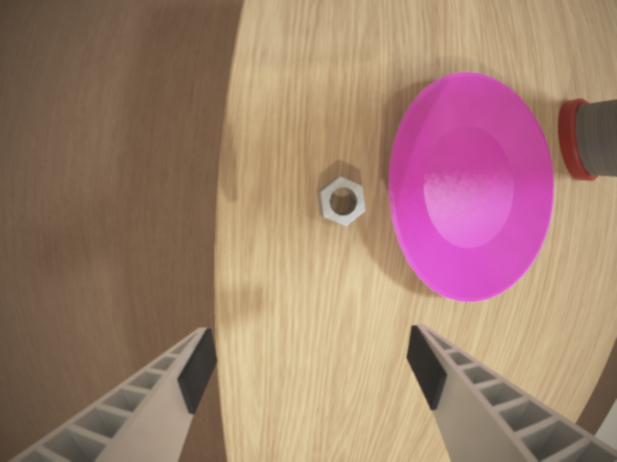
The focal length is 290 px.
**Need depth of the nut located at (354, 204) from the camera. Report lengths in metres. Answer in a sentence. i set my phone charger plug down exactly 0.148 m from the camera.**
The camera is separated from the nut located at (354, 204) by 0.176 m.

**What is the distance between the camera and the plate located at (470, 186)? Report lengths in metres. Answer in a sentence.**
The distance from the camera to the plate located at (470, 186) is 0.192 m.

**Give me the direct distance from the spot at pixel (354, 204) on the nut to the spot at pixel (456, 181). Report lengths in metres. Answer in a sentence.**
The straight-line distance between the spot at pixel (354, 204) on the nut and the spot at pixel (456, 181) is 0.082 m.

